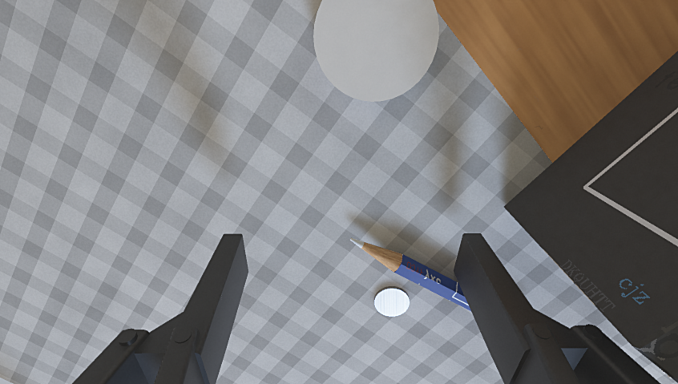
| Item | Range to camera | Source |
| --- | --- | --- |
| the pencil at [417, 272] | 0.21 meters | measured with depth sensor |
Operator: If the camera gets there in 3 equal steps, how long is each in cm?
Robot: 7
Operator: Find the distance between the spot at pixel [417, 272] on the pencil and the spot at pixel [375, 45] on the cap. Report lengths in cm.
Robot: 13.4
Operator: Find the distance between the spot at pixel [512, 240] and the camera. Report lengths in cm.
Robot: 21.3
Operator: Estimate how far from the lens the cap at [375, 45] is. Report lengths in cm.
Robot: 15.8
